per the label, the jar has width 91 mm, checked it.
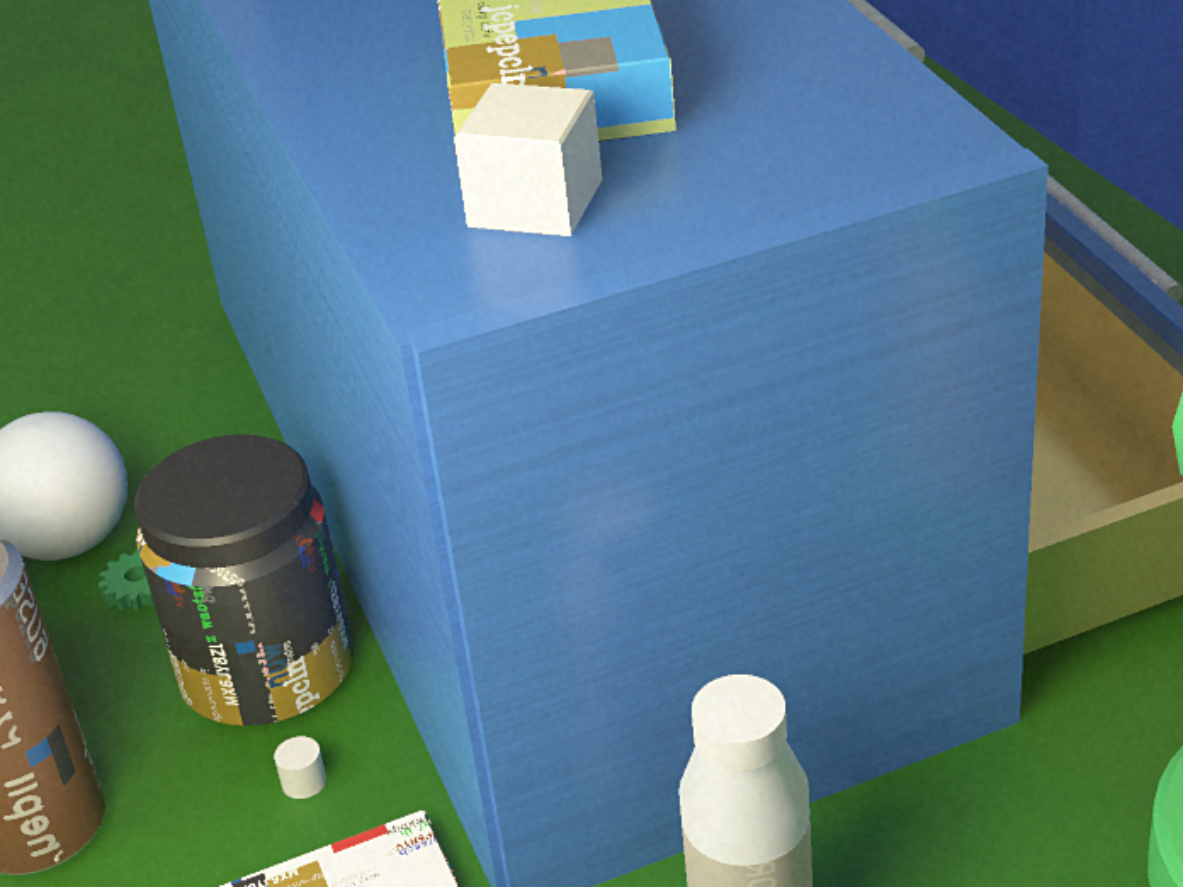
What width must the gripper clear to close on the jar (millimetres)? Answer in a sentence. The jar measures 91 mm across.
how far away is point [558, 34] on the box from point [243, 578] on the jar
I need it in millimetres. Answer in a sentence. Measured in 3D, the distance from point [243, 578] on the jar to point [558, 34] on the box is 316 mm.
